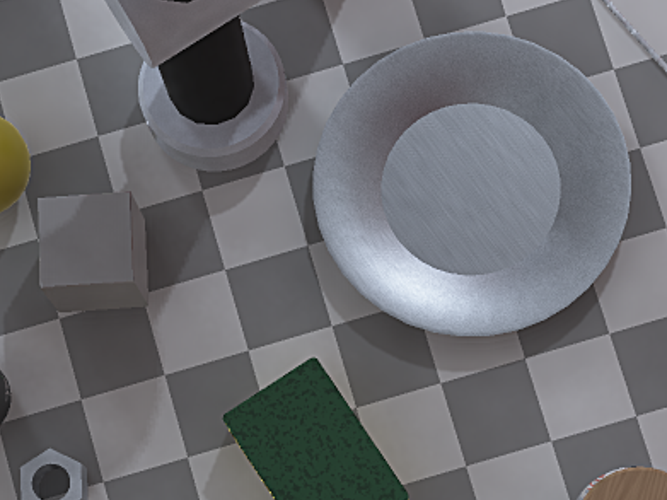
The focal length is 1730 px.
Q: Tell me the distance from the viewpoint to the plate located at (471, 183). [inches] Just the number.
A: 43.9
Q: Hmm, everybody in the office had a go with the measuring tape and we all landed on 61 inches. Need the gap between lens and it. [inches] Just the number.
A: 61
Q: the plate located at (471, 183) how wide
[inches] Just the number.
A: 11
